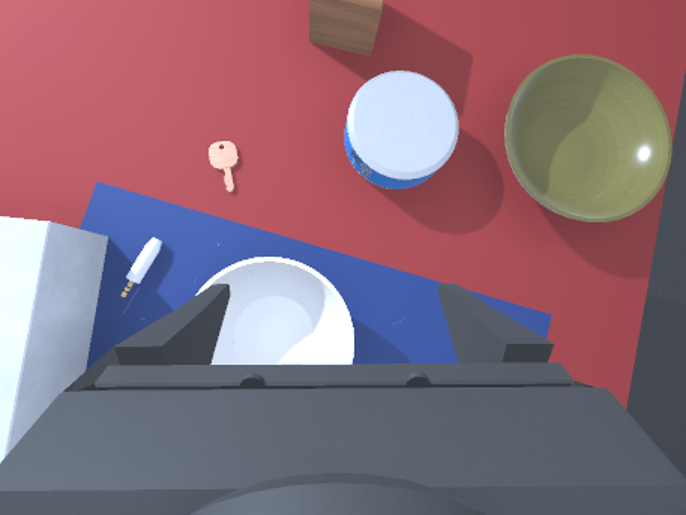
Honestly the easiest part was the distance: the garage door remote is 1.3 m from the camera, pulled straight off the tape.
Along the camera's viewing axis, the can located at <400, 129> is 0.264 m out.
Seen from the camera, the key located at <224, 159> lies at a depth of 0.283 m.
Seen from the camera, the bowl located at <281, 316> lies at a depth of 0.275 m.
